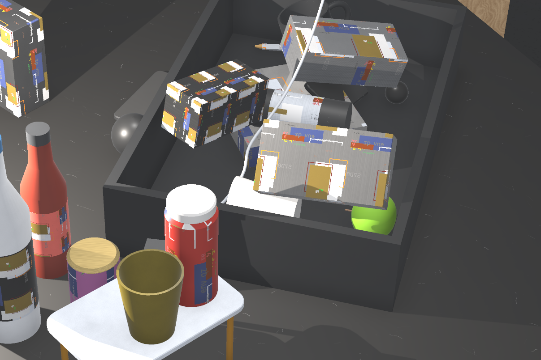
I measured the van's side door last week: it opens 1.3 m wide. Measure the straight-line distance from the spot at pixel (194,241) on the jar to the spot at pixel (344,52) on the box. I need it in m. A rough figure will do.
0.6
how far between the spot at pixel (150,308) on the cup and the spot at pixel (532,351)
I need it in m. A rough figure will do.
0.5
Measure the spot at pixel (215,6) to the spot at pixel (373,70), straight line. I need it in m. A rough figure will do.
0.3
